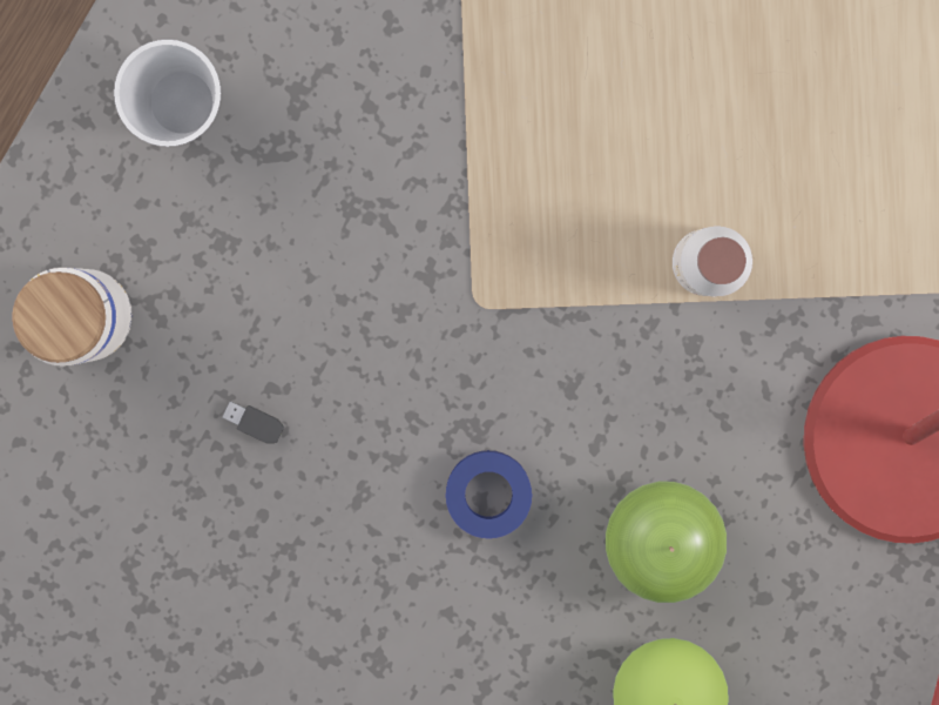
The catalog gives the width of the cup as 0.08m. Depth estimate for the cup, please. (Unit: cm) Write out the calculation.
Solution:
Actual size = 8.0 cm, as given
Edges: (115, 92), (220, 92)
Size in the image = 220 - 115 = 105 px
Focal length ≈ 2350 px
Depth = focal length × actual size / size in the image = 2350 × 8.0 / 105 = 179.0 cm
